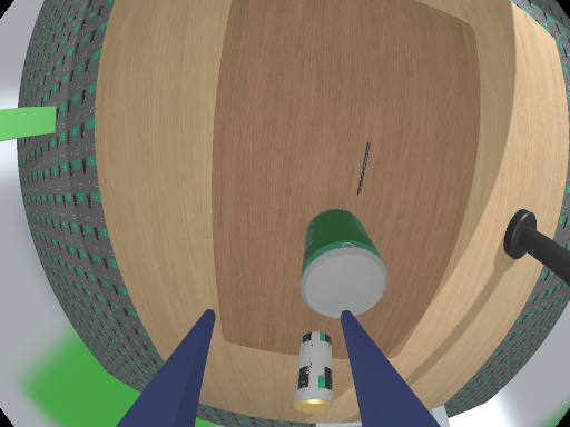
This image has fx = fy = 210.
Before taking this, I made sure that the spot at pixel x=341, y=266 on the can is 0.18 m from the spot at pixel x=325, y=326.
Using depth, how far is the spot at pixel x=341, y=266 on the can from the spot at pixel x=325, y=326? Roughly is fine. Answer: 0.18 m
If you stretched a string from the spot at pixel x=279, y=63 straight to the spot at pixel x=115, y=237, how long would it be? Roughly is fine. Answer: 0.34 m
